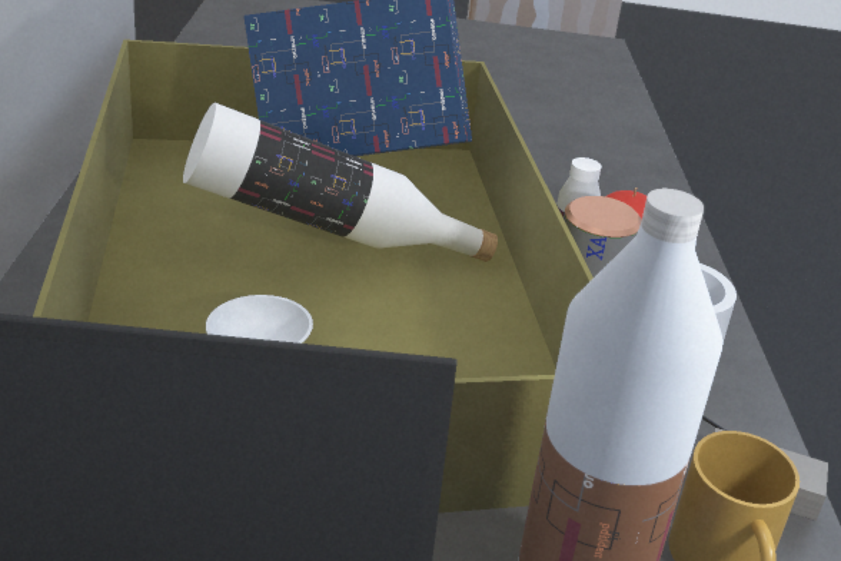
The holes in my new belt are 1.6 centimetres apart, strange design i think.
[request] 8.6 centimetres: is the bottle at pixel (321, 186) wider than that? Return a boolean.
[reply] false
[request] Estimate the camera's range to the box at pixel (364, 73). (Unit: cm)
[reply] 98.4 centimetres
